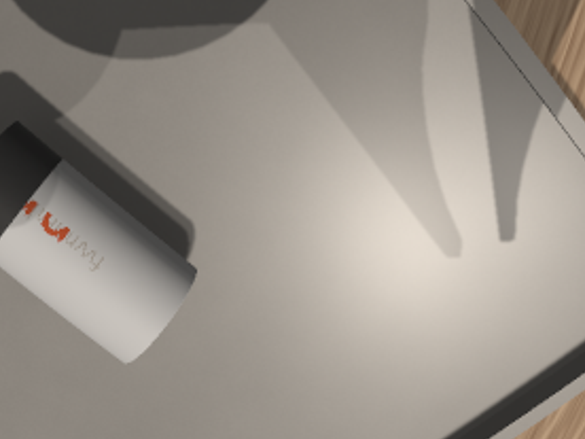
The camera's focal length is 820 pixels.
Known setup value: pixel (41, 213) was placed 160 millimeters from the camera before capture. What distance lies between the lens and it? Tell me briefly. 160 millimeters.
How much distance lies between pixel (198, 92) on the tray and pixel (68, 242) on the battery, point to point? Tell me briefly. Straight line: 42 millimeters.
